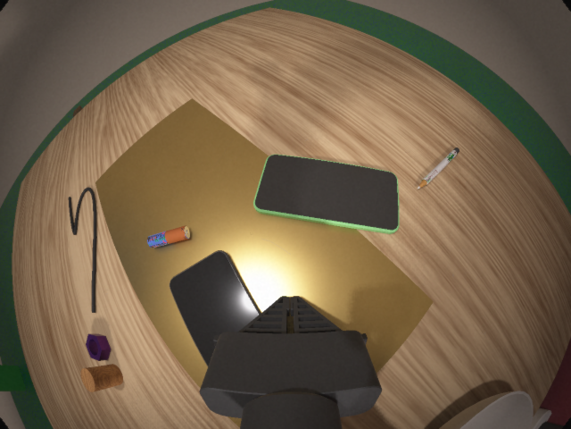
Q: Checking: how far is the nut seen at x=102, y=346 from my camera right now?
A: 6.2 in
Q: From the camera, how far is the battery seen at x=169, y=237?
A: 8.1 in
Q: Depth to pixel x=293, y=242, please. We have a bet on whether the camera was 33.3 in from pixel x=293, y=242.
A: 8.2 in
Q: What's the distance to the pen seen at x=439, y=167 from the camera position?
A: 8.7 in
